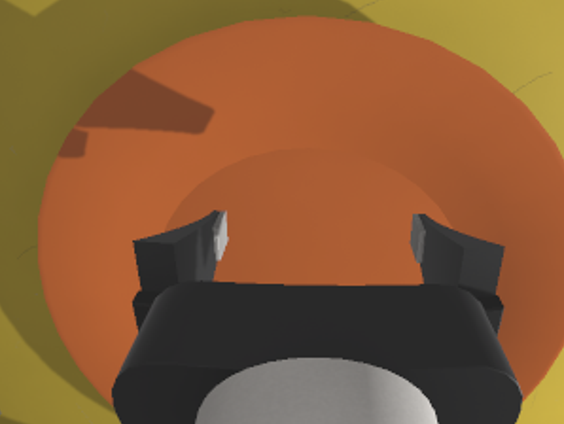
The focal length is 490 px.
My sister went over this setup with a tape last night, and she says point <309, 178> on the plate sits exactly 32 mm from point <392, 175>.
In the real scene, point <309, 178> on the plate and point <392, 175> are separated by 32 mm, point to point.
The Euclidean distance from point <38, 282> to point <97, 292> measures 45 mm.
